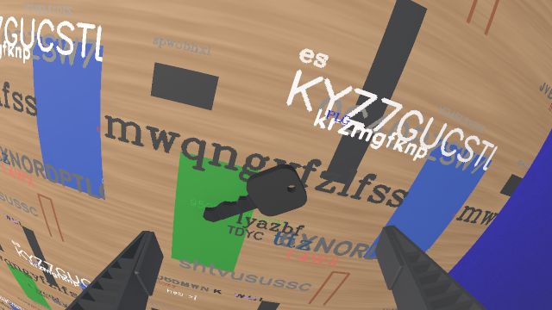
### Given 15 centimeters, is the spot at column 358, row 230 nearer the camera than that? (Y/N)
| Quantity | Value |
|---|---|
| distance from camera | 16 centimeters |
N

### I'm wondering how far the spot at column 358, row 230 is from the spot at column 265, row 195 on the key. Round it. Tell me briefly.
It comes to 6 centimeters.

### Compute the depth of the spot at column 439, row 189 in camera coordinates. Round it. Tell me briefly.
15 centimeters.

